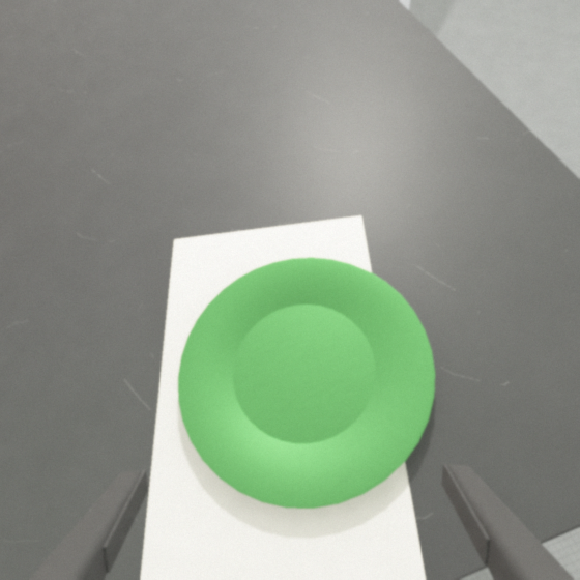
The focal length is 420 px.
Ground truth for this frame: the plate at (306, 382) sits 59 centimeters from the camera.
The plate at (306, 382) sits 59 centimeters from the camera.
